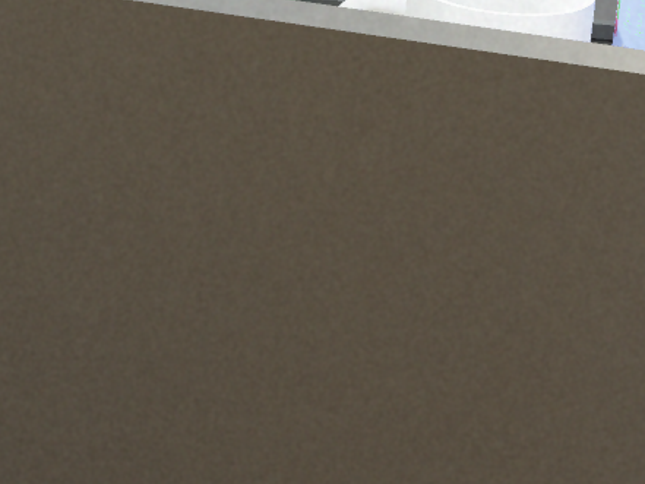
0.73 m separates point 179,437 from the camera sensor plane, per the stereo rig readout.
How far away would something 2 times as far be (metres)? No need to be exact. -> 1.46 m
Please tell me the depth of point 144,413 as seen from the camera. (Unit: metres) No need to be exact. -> around 0.73 m
